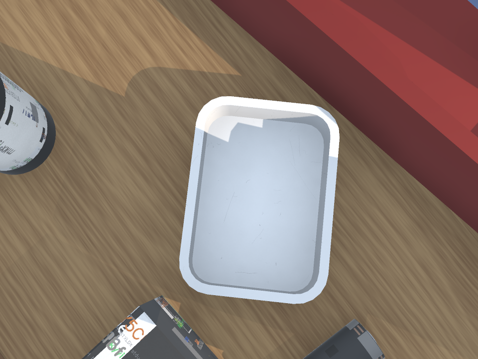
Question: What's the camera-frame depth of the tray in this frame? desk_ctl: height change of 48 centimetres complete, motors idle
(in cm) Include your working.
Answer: Physical size ≈ 8.1 cm
Edges: (188, 191), (333, 207)
Apparent size = √((333 - 188)² + (207 - 191)²) = 146 px
Focal length ≈ 540 px
Depth = focal length · physical size / apparent size = 540 · 8.1 / 146 = 30.0 cm
